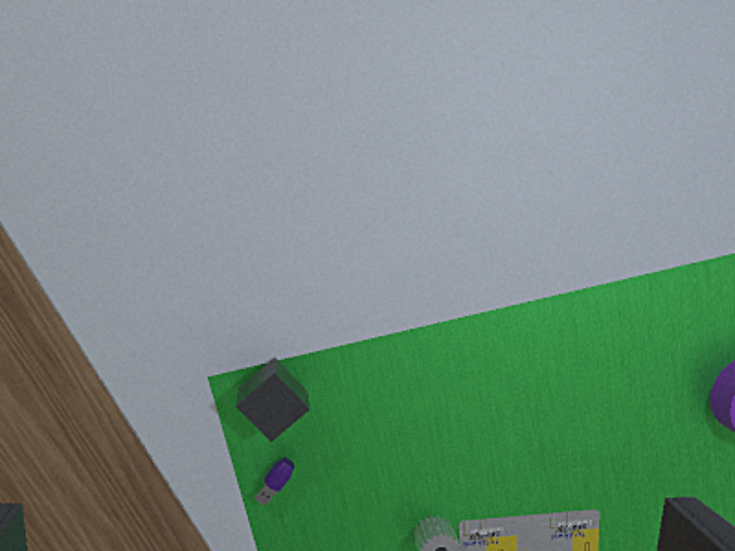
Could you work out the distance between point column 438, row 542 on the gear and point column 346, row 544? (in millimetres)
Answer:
Straight line: 57 mm.
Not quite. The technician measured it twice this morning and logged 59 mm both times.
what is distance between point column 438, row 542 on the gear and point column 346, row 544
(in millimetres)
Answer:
It comes to 59 mm.
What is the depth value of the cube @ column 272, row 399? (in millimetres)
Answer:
373 mm from the camera.
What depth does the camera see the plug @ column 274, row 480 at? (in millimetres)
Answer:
399 mm.
